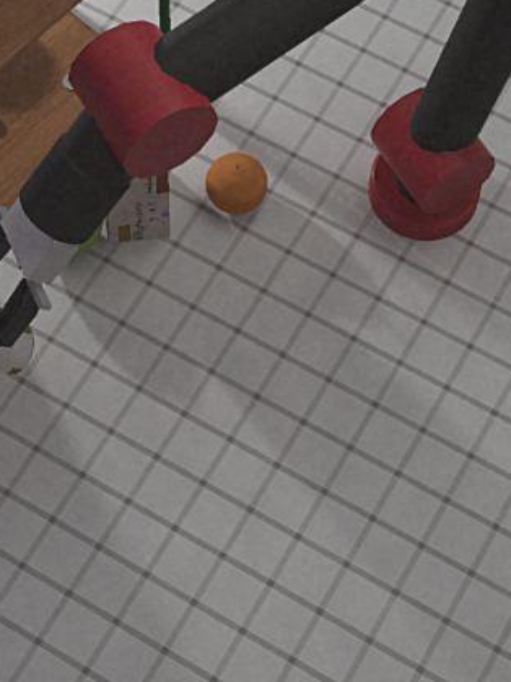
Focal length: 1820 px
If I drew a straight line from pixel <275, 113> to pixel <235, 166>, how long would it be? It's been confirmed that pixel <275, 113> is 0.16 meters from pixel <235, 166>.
0.16 meters.
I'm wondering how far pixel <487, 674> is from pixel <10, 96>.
About 0.97 meters.
